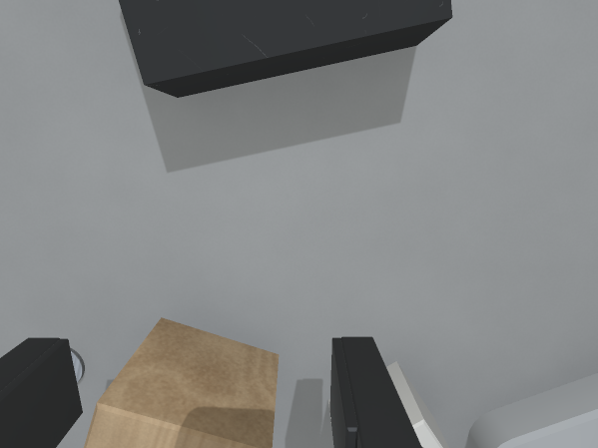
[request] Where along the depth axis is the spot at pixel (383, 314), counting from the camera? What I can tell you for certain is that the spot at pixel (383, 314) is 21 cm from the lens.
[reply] That's 21 cm.
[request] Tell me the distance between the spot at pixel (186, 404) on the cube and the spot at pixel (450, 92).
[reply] Straight line: 20 cm.
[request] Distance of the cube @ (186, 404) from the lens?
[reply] The depth is 15 cm.
